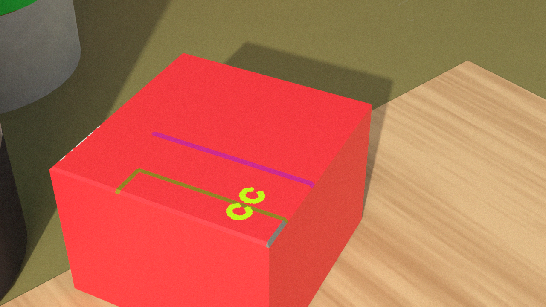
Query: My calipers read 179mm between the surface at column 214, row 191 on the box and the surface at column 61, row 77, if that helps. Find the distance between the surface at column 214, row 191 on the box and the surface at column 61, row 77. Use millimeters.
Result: Straight line: 179mm.
